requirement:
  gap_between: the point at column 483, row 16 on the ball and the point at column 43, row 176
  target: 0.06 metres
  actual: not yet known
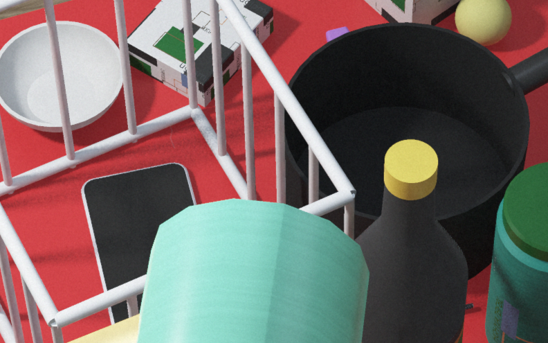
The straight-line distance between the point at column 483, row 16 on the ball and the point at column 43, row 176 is 0.34 metres.
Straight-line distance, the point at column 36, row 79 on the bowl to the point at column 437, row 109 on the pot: 0.3 metres.
